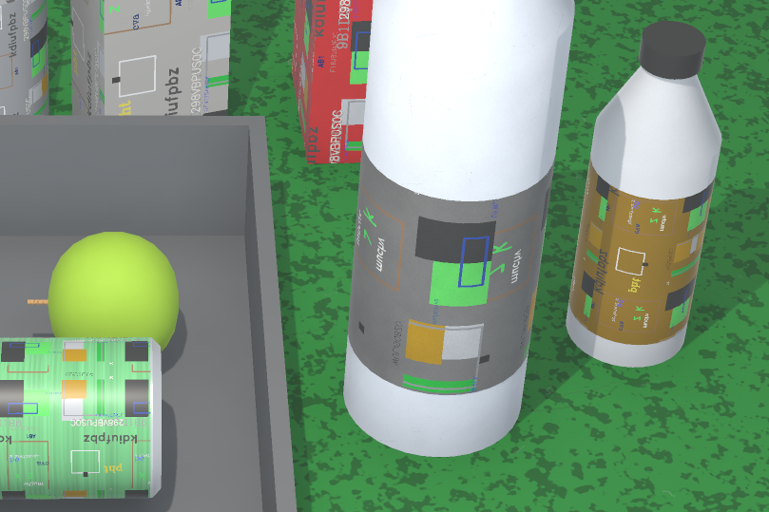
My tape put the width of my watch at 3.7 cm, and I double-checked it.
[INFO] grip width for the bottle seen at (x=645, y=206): 6 cm.
